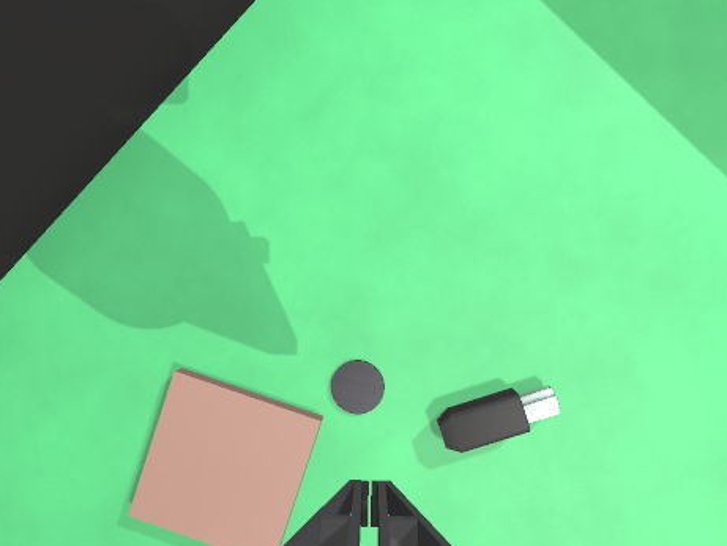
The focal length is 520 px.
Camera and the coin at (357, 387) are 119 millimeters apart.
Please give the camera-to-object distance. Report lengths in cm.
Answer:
11.9
